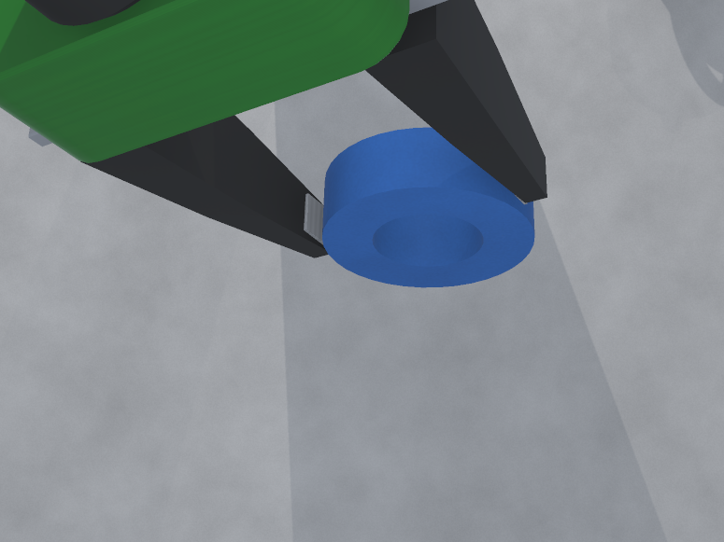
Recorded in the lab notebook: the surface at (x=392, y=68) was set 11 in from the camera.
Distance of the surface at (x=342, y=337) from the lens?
The depth is 28 in.

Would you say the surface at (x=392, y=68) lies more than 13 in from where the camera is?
no

